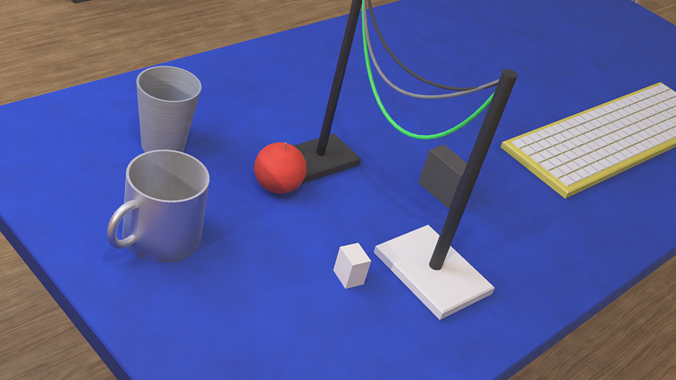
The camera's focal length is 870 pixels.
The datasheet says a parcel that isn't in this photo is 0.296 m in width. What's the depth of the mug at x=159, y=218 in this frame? Roughly 0.945 m.
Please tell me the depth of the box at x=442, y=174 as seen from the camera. Roughly 1.16 m.
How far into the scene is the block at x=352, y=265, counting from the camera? Roughly 0.993 m.
